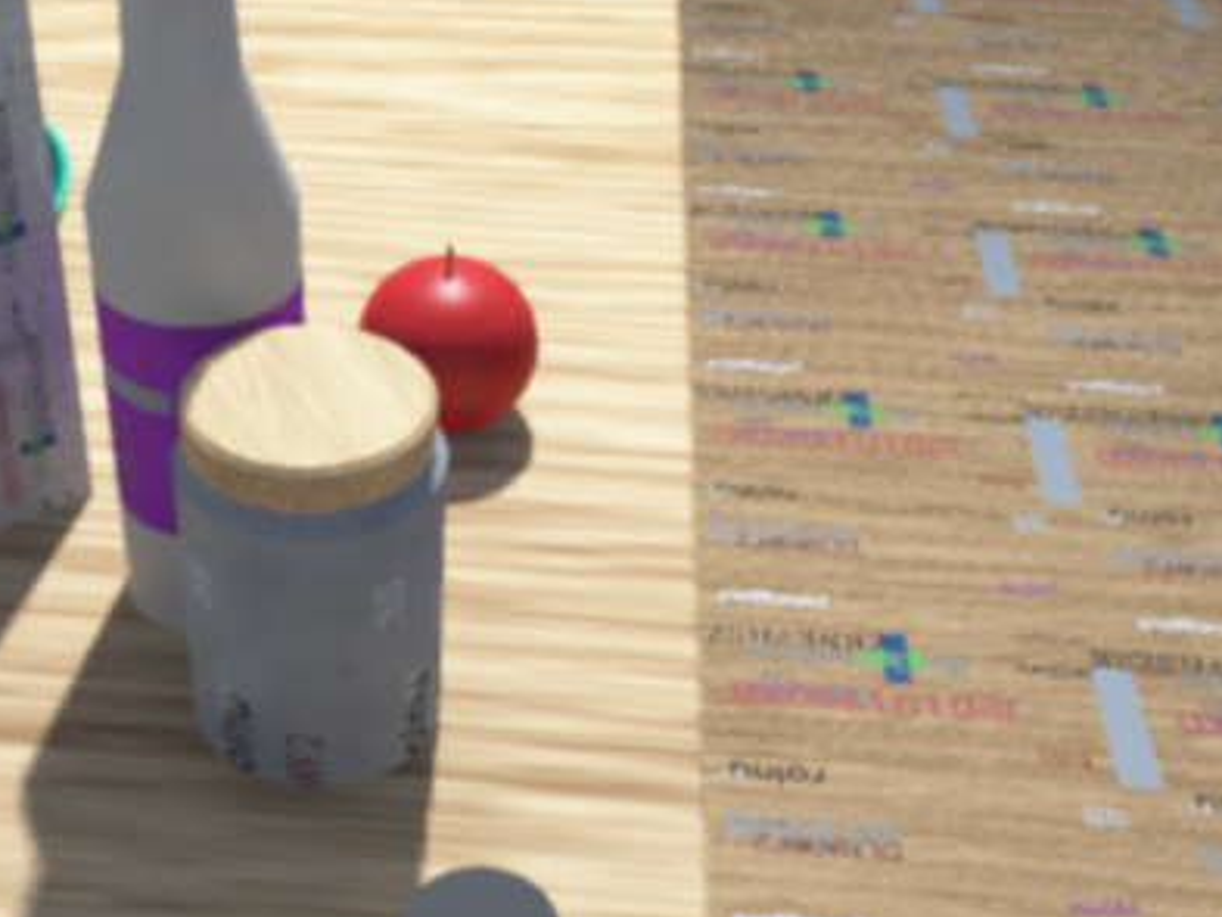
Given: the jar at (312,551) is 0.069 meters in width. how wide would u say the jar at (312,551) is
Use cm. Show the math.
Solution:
Real size = 6.9 cm, as given
Answer: 6.9 cm
